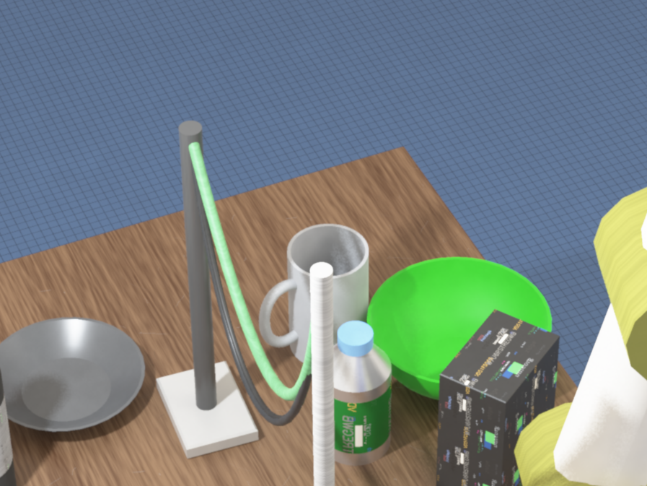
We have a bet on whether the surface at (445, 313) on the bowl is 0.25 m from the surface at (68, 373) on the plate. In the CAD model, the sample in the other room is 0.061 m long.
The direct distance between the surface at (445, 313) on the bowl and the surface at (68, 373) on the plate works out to 0.35 m.
